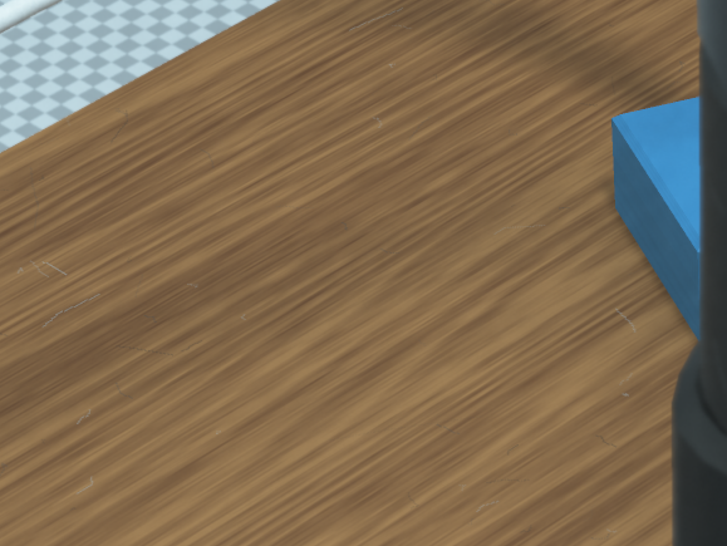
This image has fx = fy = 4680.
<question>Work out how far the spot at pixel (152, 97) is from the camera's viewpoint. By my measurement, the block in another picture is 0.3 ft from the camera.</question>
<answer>approximately 4.5 ft</answer>
